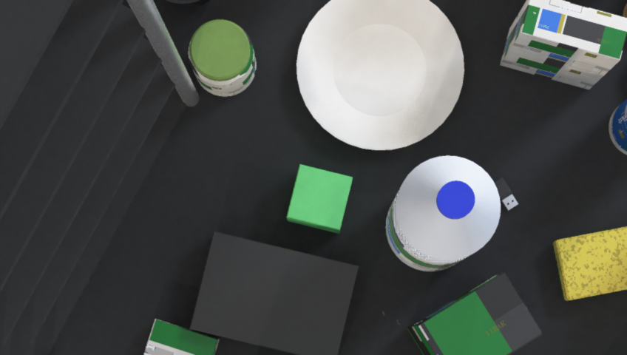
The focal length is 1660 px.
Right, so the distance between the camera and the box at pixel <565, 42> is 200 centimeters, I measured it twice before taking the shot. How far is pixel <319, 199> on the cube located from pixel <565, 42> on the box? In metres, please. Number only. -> 0.38
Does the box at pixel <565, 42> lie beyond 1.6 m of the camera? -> Yes
